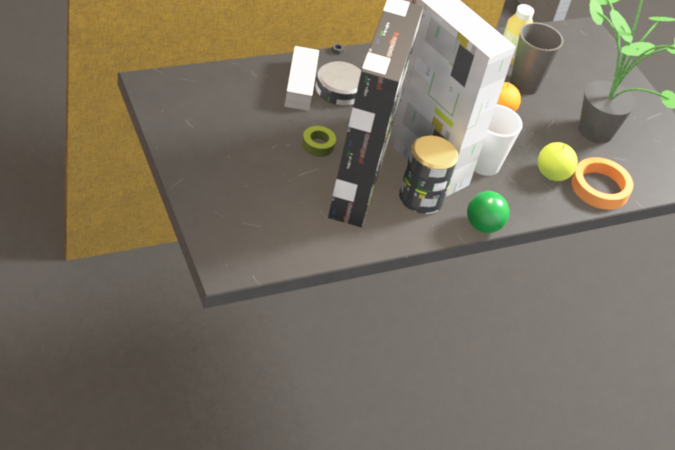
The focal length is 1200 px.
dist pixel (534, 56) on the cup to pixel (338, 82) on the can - 0.35 m
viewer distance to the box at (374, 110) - 1.71 m
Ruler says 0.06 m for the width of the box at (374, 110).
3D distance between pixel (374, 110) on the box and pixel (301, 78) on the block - 0.36 m
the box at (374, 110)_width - 0.06 m
